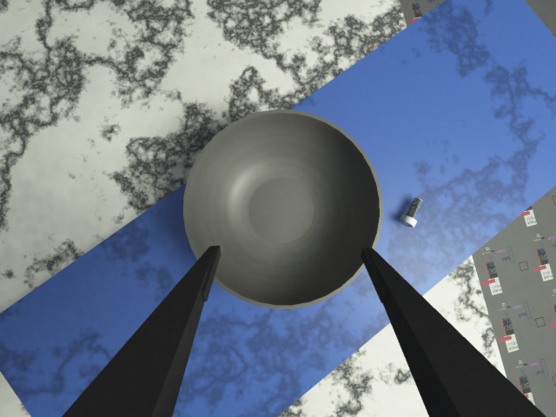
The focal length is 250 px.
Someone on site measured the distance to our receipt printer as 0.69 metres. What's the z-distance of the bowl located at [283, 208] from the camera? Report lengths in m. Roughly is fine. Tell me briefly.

The bowl located at [283, 208] sits 0.25 metres from the camera.

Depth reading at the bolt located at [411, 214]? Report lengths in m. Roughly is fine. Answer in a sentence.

In camera coordinates, the bolt located at [411, 214] has a depth of 0.25 metres.

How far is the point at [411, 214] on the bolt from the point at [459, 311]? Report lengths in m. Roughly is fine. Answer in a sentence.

Measured point to point, the point at [411, 214] on the bolt and the point at [459, 311] are 0.11 metres apart.

